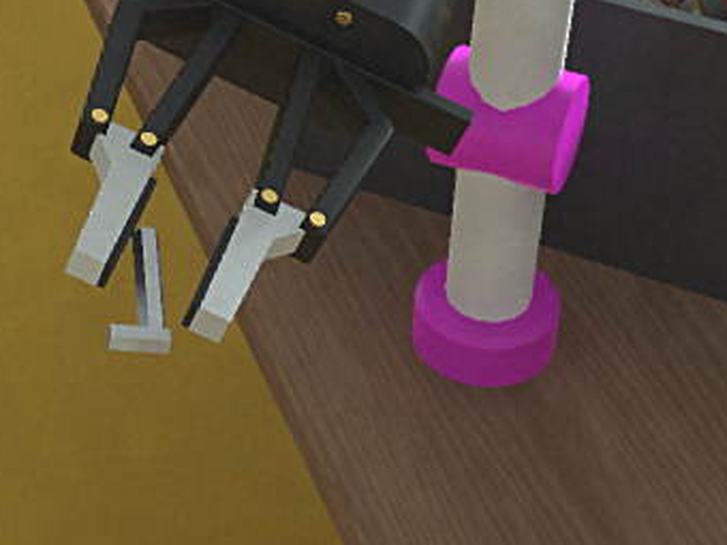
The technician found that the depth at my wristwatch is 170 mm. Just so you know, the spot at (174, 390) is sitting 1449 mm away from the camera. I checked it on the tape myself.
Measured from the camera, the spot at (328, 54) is 412 mm away.
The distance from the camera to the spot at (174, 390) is 1449 mm.
